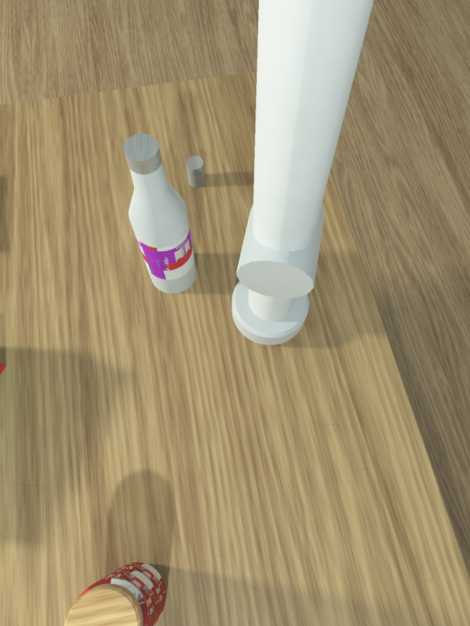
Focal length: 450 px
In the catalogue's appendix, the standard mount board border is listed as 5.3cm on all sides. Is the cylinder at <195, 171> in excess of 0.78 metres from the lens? Nope
